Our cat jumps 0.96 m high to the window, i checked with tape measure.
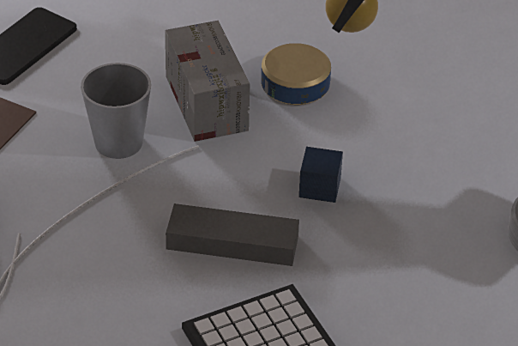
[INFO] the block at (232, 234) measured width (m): 0.05
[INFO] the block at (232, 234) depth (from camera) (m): 1.7
